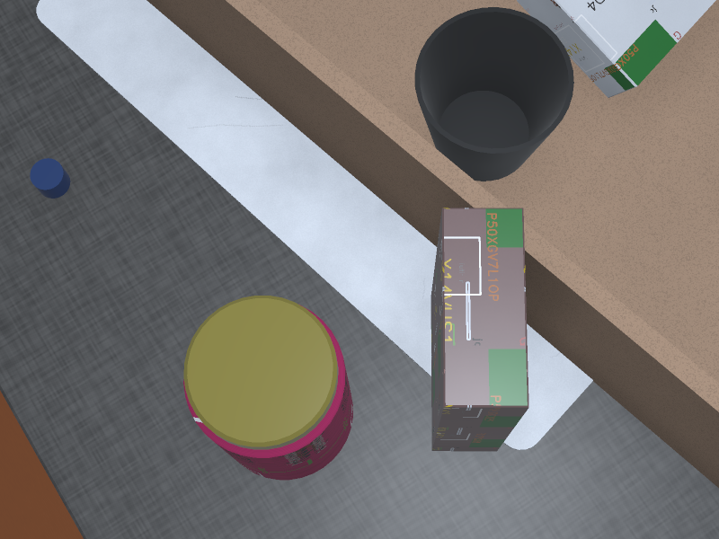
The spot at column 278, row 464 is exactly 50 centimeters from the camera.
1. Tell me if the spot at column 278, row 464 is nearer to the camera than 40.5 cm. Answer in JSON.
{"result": false}
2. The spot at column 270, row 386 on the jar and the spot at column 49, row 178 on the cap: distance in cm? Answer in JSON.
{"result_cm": 20.7}
